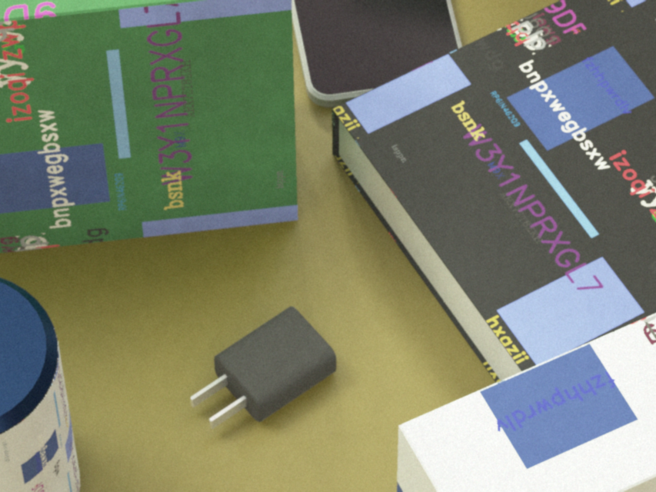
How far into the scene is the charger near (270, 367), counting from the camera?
115.7 cm.

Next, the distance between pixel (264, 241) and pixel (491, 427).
17.6 cm.

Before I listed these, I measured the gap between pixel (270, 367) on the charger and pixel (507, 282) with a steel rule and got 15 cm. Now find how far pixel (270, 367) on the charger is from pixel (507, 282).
15 cm.

